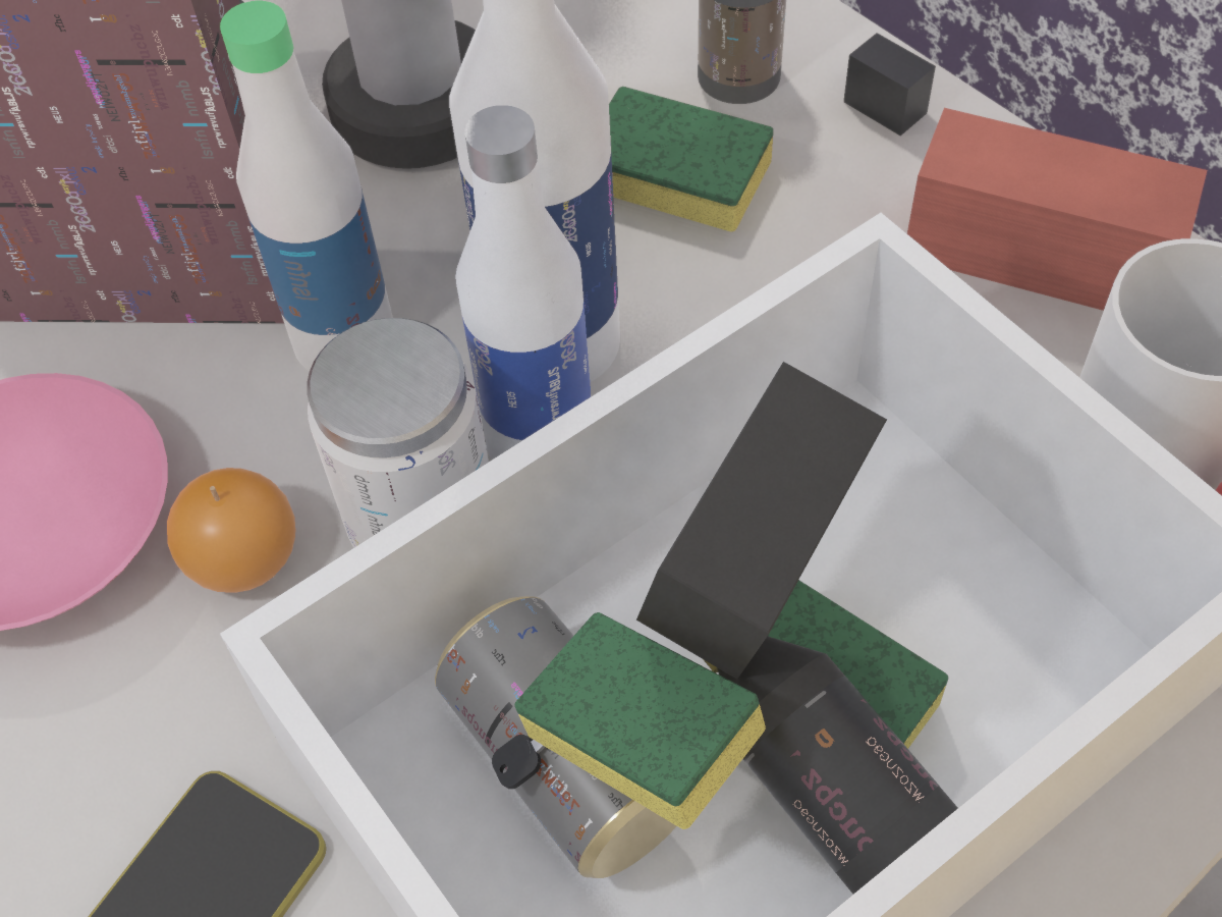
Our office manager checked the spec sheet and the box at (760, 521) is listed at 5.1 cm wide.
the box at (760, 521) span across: 5.1 cm.
